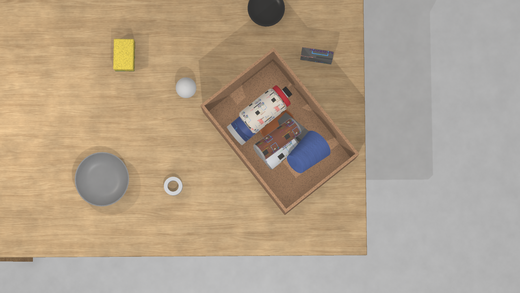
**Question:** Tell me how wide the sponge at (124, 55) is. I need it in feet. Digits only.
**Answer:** 0.2

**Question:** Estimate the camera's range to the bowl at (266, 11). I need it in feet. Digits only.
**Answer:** 12.2

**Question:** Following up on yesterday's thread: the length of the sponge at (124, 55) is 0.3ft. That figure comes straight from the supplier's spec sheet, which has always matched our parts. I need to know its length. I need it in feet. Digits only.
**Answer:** 0.3

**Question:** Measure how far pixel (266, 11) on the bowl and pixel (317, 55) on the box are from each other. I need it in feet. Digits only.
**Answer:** 0.7

